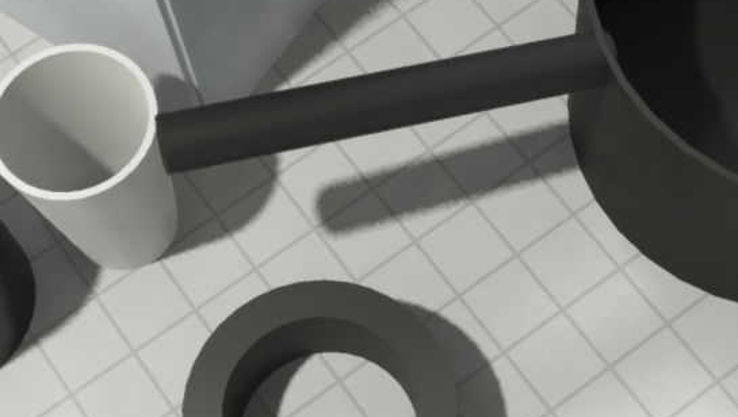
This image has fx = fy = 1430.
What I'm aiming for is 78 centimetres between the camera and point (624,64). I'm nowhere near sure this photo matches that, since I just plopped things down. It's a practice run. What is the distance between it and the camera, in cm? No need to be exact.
65 centimetres
